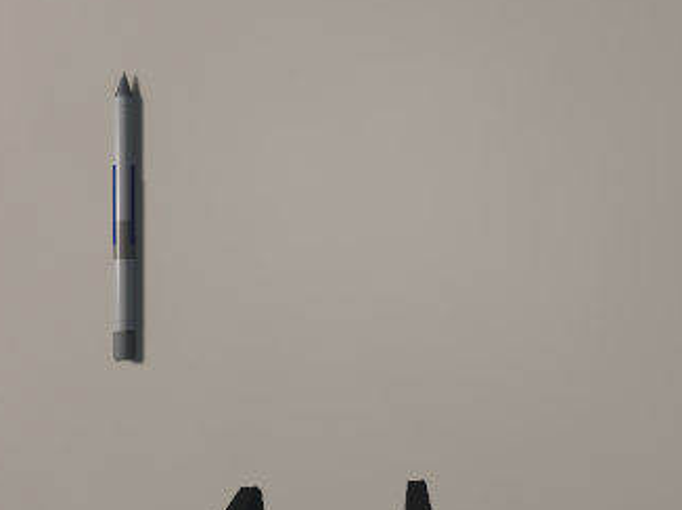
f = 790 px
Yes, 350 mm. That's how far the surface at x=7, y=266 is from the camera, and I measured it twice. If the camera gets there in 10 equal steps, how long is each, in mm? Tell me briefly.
That would be 35 mm.
